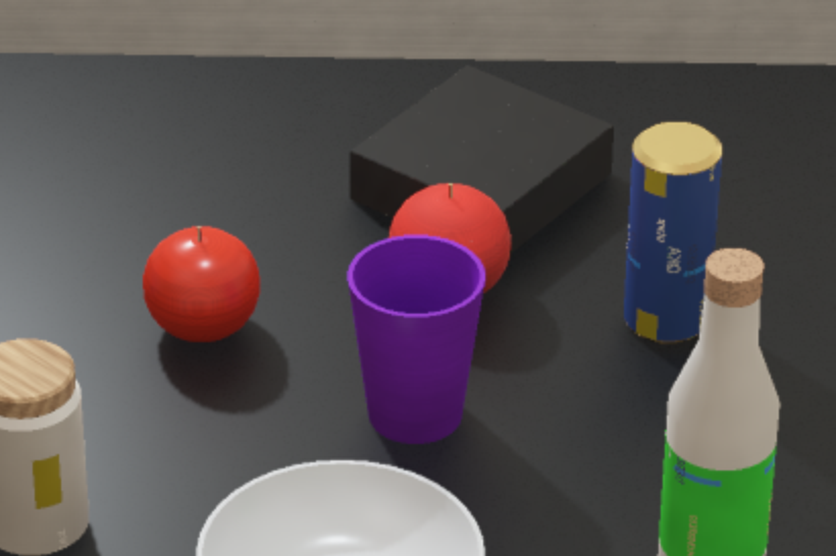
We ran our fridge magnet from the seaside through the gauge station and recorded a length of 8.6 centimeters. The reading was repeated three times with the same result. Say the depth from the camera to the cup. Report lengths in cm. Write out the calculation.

Physical size ≈ 12.3 cm
Edges: (389, 438), (423, 235)
Size in pixels = √((423 - 389)² + (438 - 235)²) = 206 px
Focal length ≈ 3600 px
Distance = focal length · physical size / size in pixels = 3600 · 12.3 / 206 = 215.0 cm
